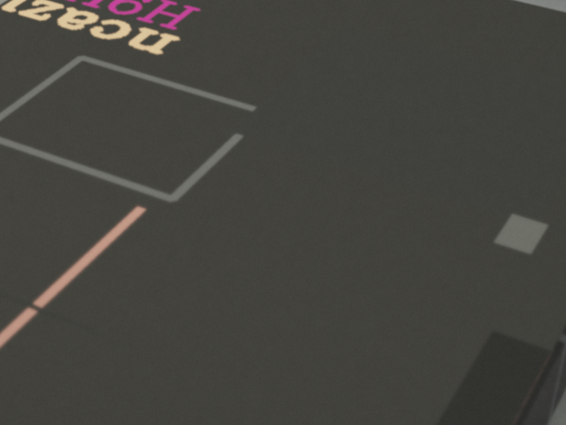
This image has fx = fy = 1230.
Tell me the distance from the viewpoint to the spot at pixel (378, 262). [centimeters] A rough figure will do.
20 cm

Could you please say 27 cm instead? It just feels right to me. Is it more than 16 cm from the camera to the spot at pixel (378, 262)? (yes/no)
yes

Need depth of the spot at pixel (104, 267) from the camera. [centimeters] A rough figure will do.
20 cm

